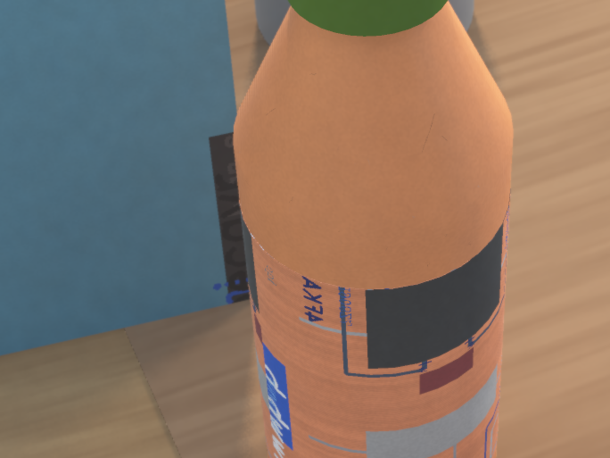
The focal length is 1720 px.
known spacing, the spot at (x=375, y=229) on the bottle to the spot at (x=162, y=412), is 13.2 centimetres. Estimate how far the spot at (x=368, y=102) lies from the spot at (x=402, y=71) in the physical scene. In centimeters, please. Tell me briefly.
I get 0.8 centimetres.
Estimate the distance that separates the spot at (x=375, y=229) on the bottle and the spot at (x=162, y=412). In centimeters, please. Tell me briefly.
I get 13.2 centimetres.
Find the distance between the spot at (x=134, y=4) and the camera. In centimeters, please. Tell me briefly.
37 centimetres from the camera.
